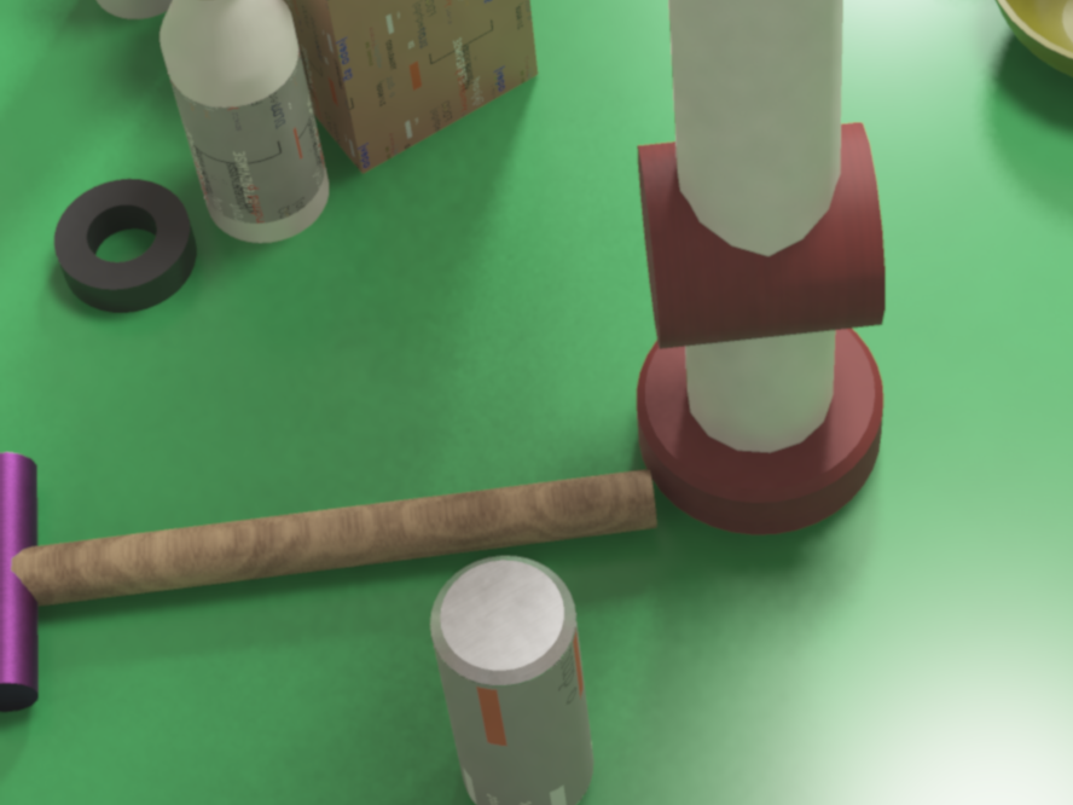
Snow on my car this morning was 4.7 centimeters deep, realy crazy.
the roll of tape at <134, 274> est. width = 6.1 centimeters
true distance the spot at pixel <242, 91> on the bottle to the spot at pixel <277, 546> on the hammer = 19.4 centimeters
